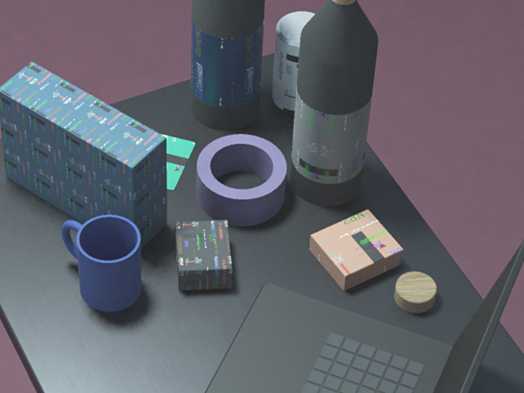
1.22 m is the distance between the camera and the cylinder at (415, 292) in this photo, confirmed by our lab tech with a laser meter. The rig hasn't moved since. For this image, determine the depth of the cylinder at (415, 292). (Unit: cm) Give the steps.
Distance from the camera ≈ 122.0 cm, as given
So the depth is 122.0 cm.
